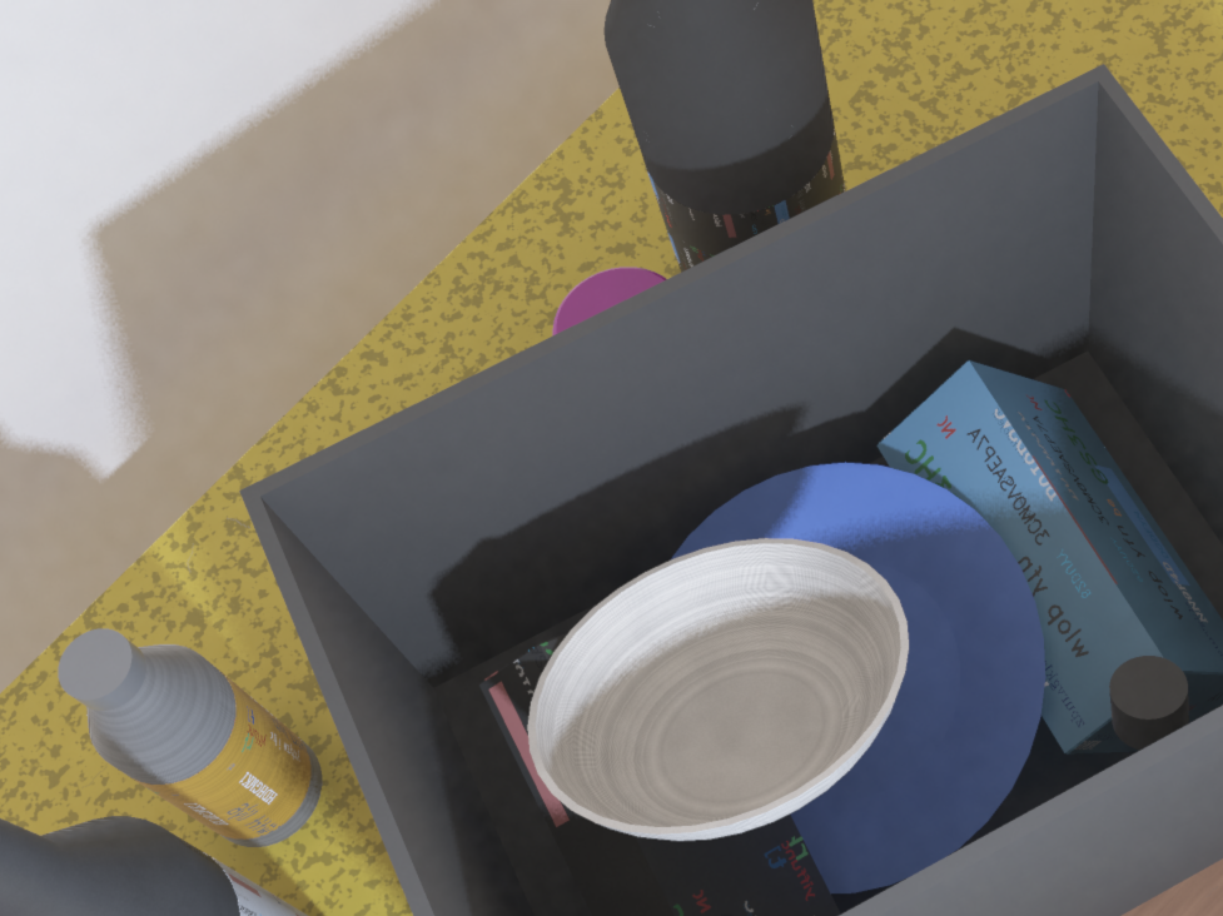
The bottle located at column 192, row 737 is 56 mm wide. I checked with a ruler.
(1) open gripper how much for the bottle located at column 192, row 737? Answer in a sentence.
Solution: The width of the bottle located at column 192, row 737 is 56 mm.
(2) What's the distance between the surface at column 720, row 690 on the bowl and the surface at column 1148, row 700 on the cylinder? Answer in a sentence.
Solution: The distance from the surface at column 720, row 690 on the bowl to the surface at column 1148, row 700 on the cylinder is 169 mm.
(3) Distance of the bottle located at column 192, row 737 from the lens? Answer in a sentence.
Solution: Measured from the camera, the bottle located at column 192, row 737 is 755 mm away.
